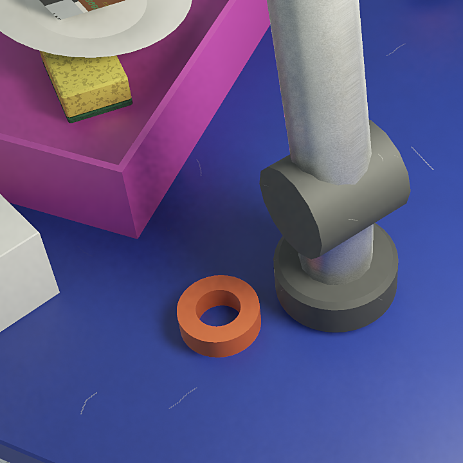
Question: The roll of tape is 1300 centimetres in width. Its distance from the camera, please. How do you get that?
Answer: 1300 centimetres can't be right, so I'll go by the picture.
Actual size: about 5.8 cm
Endpoints: (178, 322), (260, 310)
Apparent size = sqrt((260 - 178)^2 + (322 - 310)^2) = 83 px
Focal length: about 1100 px
Depth = focal length * actual size / apparent size = 1100 * 5.8 / 83 = 76.9 cm
